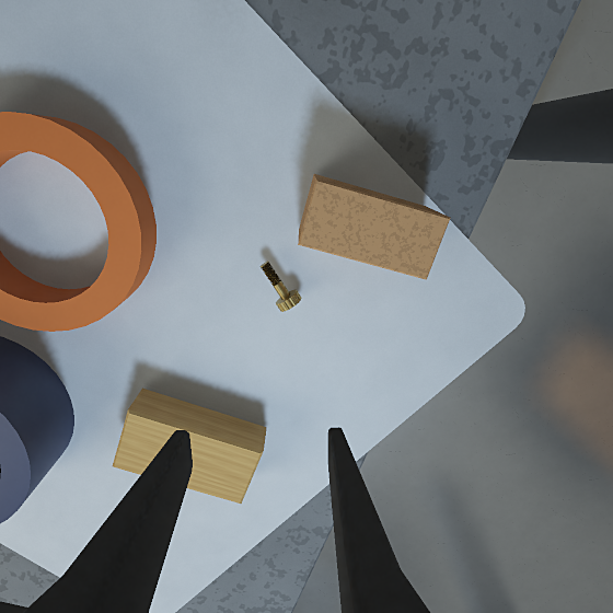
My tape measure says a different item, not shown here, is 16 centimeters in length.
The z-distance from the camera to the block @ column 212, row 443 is 25.6 centimeters.
